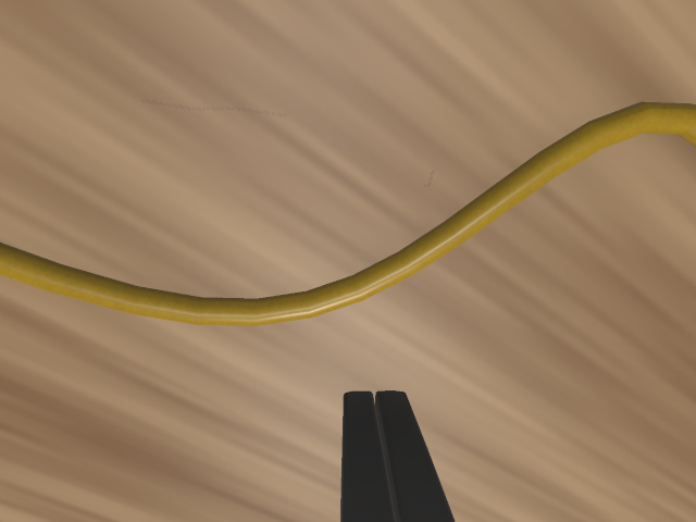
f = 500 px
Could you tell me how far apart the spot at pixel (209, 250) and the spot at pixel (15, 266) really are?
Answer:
2.9 cm
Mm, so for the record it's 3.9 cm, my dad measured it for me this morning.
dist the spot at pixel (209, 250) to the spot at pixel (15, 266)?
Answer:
3.9 cm
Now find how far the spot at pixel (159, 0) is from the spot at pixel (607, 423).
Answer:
15.7 cm
